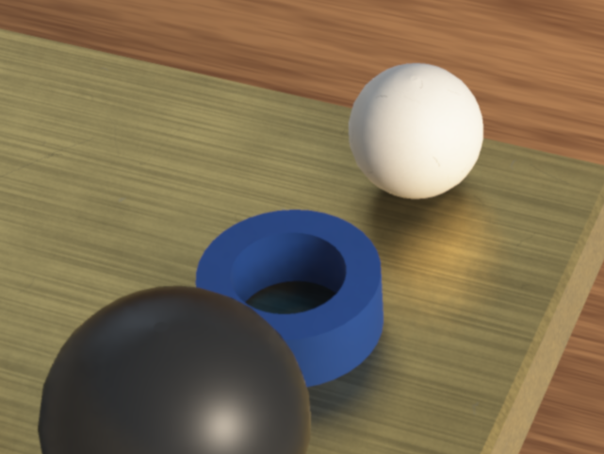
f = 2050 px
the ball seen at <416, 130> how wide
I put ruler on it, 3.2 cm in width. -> Based on your figure, 3.2 cm.
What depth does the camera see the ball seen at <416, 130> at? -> The camera is 48.1 cm from the ball seen at <416, 130>.
